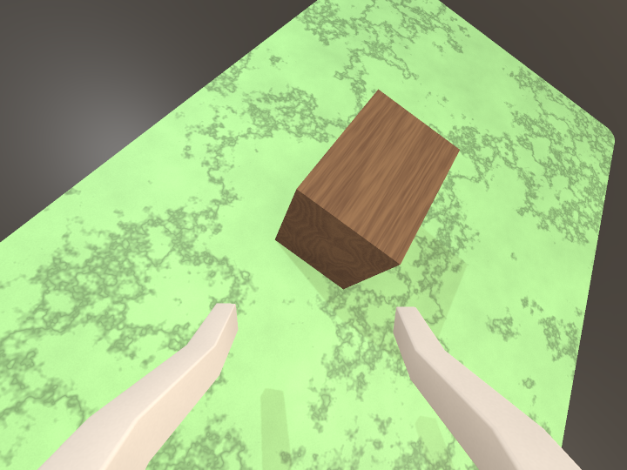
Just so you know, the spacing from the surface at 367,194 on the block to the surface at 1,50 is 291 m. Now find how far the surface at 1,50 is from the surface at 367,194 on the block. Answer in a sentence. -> It looks closer to 291 millimeters, so I'd double-check that 291 m.
